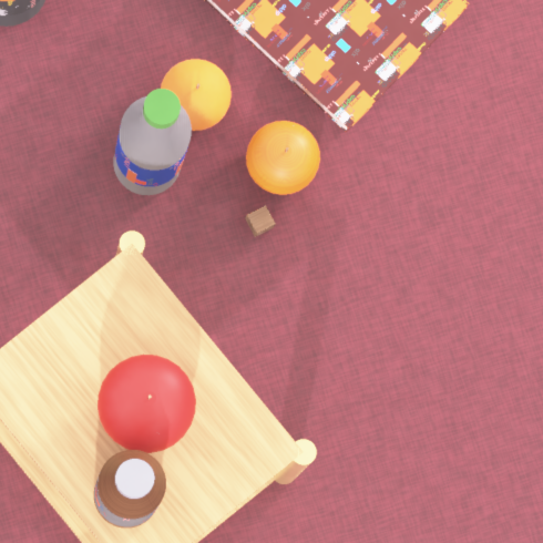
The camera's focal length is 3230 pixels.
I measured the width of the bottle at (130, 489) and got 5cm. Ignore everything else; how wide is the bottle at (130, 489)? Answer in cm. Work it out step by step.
Actual size ≈ 5.0 cm (your figure)
No estimate is needed, so the answer is 5.0 cm.
